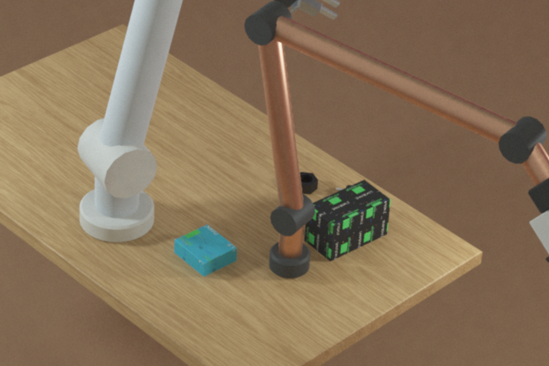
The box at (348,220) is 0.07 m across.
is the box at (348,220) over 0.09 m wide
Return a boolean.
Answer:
false
